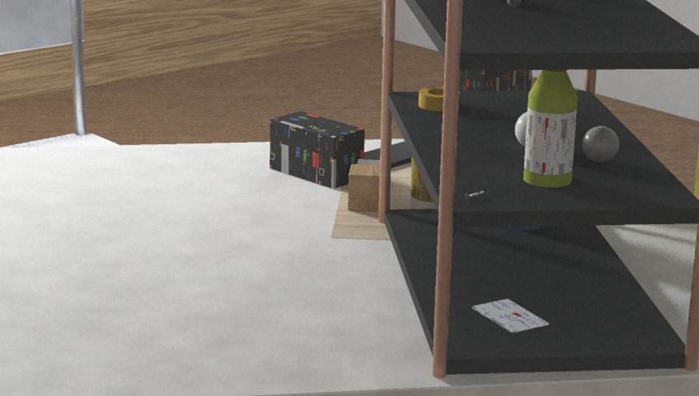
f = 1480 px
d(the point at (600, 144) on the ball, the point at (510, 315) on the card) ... 0.23 metres.
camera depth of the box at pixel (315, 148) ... 2.26 metres.
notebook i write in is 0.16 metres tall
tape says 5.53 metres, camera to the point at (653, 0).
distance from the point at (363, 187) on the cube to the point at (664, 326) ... 0.56 metres.
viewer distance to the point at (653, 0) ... 5.53 metres.
